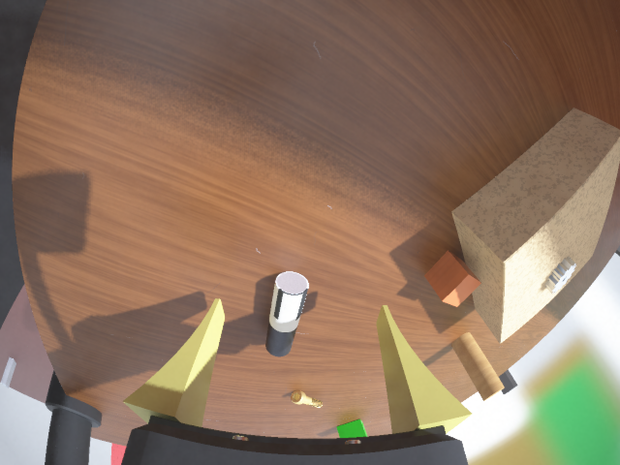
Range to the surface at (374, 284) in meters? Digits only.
0.18
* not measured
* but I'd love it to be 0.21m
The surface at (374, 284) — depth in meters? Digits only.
0.18
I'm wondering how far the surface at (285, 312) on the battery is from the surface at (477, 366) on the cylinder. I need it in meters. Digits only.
0.26
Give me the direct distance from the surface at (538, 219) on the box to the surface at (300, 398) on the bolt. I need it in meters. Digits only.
0.26
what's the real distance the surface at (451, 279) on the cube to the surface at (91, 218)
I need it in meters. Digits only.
0.22
